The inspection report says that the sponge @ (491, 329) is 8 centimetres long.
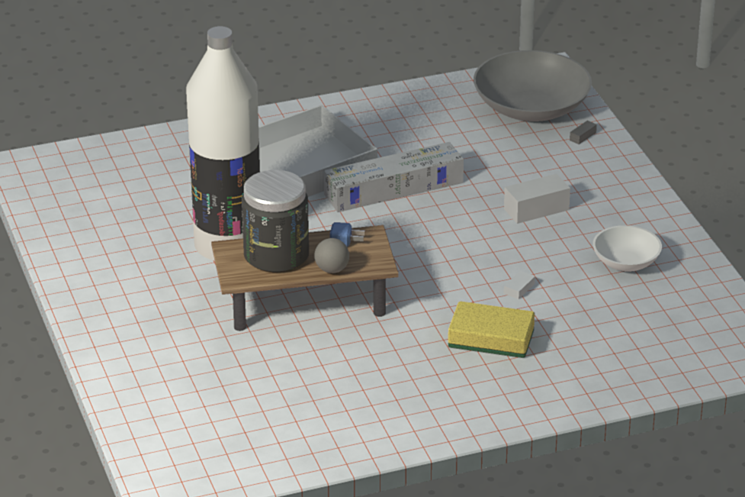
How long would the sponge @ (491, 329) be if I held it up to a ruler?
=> The true length of the sponge @ (491, 329), not its pixel size, is 8 centimetres.
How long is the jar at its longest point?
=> The true length of the jar, not its pixel size, is 10 centimetres.
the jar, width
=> The width of the jar is 6 centimetres.
